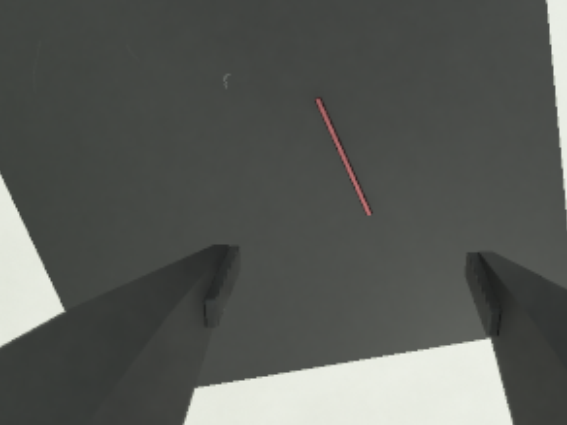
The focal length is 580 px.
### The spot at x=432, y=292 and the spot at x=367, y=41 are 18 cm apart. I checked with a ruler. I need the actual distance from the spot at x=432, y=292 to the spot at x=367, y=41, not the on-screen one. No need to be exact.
18 cm, going by the figure you gave.

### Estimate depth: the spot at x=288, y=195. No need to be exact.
The depth is 39 cm.

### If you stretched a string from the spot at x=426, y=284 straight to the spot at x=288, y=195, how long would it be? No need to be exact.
Straight line: 12 cm.

